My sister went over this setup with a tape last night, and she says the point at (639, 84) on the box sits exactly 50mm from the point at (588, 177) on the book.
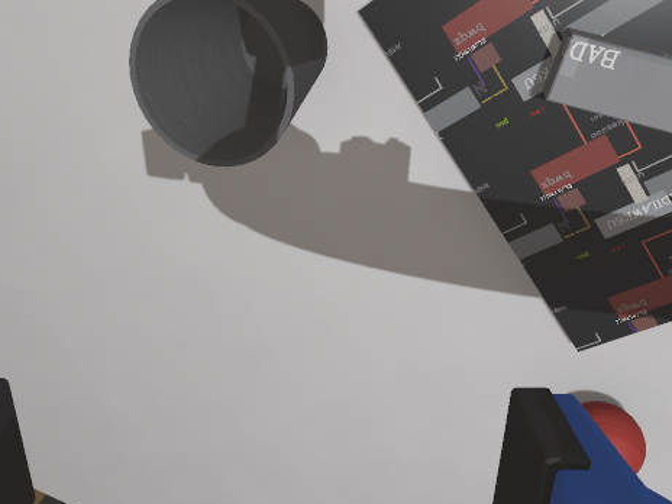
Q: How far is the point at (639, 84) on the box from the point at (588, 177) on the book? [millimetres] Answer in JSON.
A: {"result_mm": 50}
